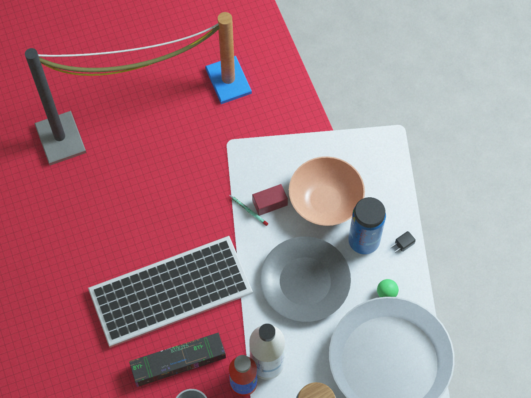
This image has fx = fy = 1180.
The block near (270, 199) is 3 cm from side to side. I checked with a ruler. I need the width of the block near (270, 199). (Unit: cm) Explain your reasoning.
Actual size: about 3.0 cm (as stated)
So the width is 3.0 cm.
